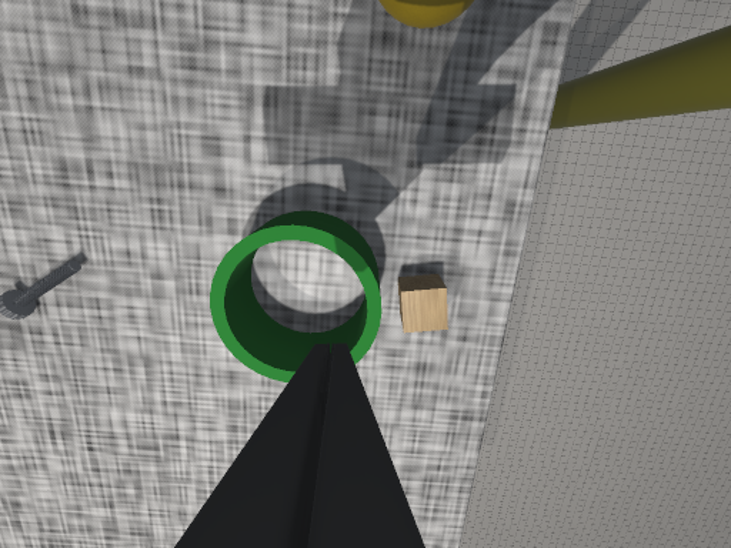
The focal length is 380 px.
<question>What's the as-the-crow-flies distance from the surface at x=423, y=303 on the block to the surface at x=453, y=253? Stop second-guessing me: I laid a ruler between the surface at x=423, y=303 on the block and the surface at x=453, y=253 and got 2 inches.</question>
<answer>2 inches.</answer>
